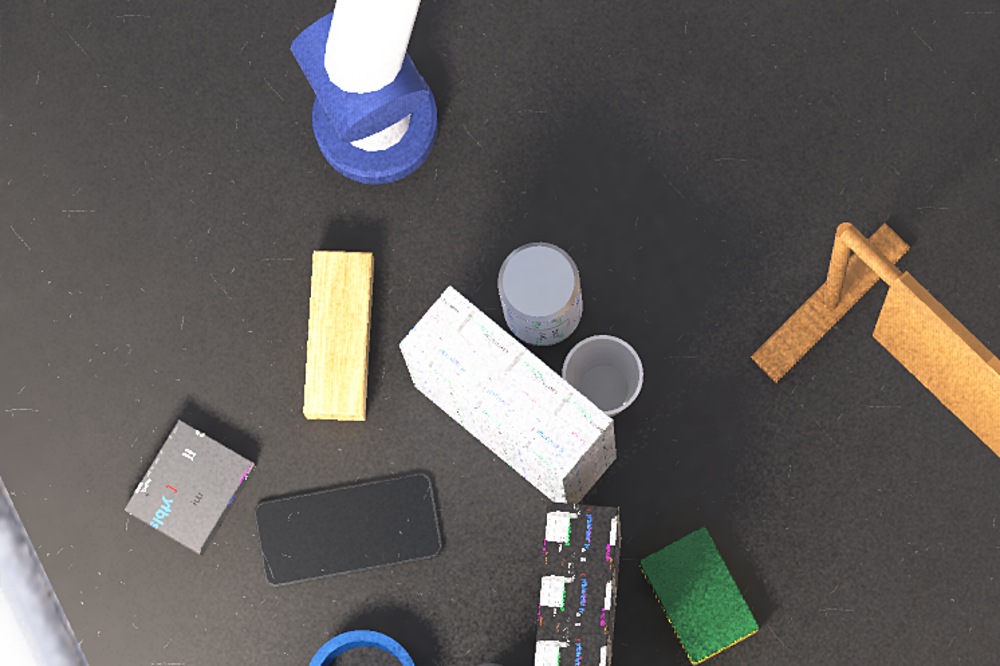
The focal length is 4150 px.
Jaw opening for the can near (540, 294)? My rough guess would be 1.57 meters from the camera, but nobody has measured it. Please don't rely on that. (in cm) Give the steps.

Distance ≈ 334.7 cm
Opposite edges: (501, 299), (579, 289)
Size in the image = sqrt((579 - 501)^2 + (299 - 289)^2) = 79 px
Actual size = distance * size in the image / focal length = 334.7 * 79 / 4150 = 6.4 cm
